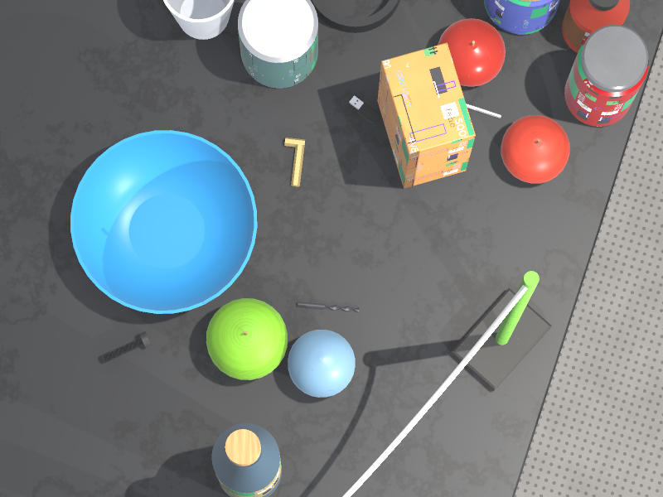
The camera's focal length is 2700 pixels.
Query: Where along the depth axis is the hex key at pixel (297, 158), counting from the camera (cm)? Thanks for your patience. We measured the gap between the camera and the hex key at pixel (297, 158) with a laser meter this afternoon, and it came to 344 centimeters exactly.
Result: 344 centimeters.
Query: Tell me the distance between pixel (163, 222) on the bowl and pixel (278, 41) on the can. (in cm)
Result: About 29 centimeters.
